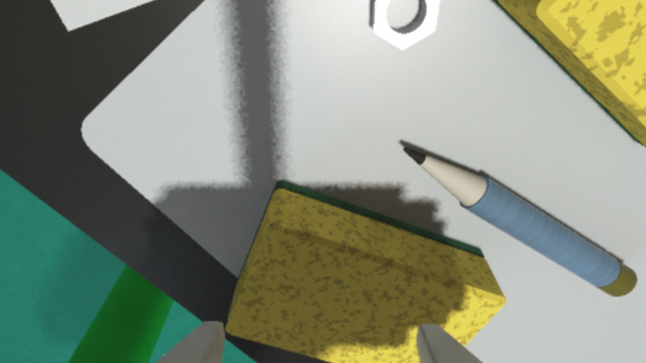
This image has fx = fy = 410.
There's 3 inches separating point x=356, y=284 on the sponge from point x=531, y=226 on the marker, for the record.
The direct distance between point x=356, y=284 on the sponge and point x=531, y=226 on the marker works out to 3 inches.
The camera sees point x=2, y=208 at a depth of 40 inches.
